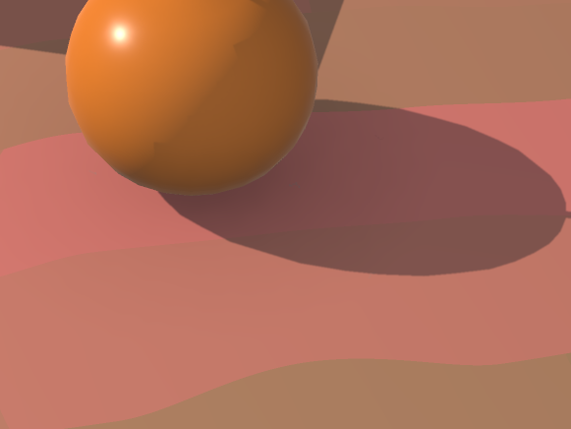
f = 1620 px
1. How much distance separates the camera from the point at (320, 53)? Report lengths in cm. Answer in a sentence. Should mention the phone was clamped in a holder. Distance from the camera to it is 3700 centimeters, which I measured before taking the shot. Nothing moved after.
3700 centimeters can't be right. It looks like about 46.9 centimeters.
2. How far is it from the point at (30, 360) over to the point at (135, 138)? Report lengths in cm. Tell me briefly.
approx 5.8 centimeters
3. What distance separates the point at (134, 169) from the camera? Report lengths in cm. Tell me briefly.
Approximately 40.2 centimeters.
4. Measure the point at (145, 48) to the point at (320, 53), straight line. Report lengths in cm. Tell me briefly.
Estimated: 9.4 centimeters.
